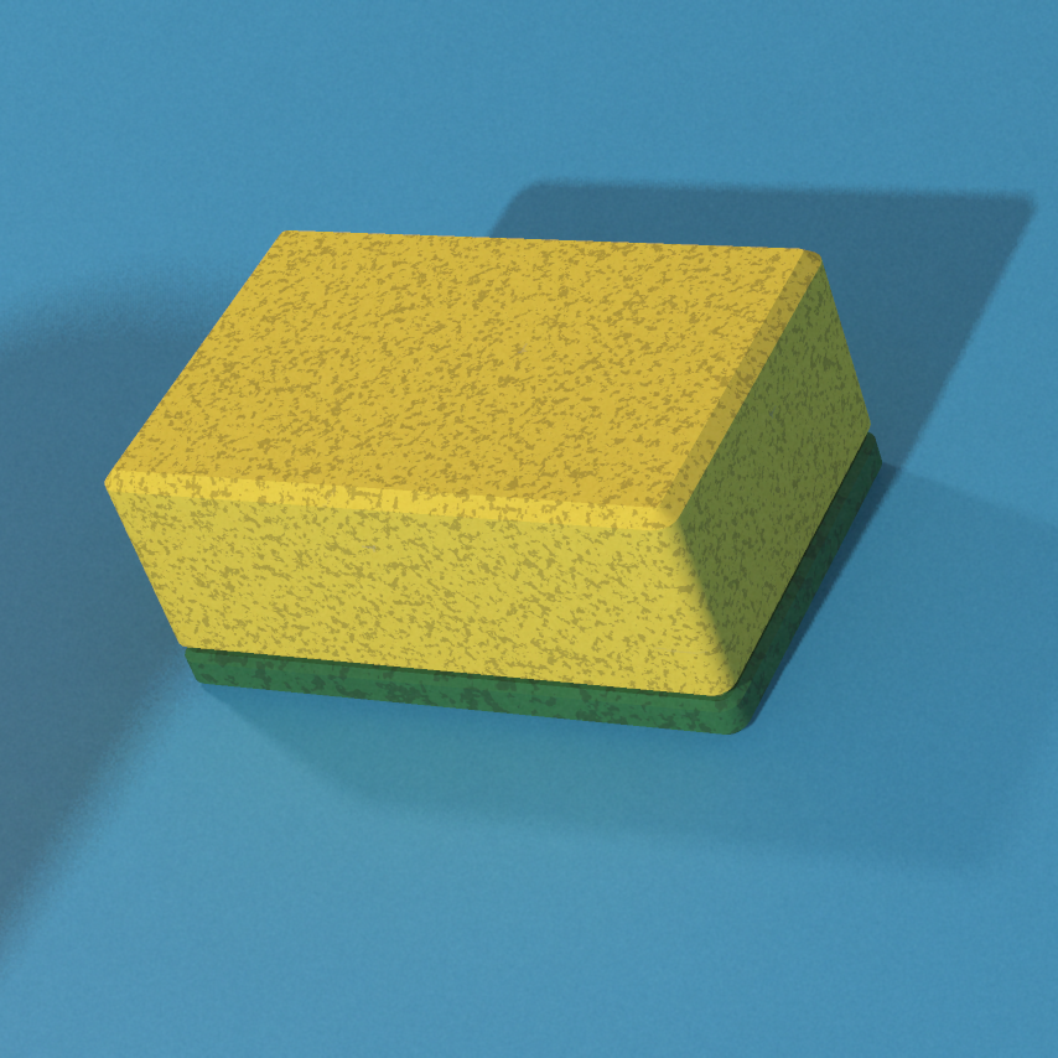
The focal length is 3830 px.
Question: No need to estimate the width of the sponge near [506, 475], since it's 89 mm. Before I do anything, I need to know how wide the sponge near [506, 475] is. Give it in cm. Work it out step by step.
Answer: True size = 8.9 cm (as stated)
No estimate is needed, so the answer is 8.9 cm.
